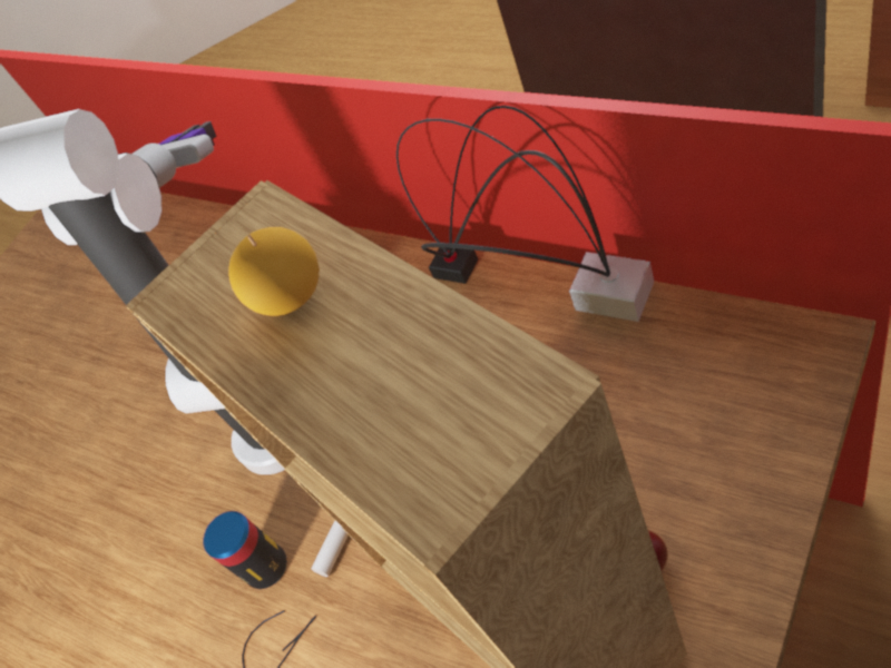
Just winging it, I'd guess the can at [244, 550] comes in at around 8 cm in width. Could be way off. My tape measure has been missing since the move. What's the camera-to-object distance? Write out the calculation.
Actual span: about 6.2 cm
Edges: (229, 569), (261, 530)
Span in pixels = sqrt((261 - 229)^2 + (569 - 530)^2) = 50 px
Focal length: about 910 px
Depth = focal length * actual span / span in pixels = 910 * 6.2 / 50 = 112.8 cm
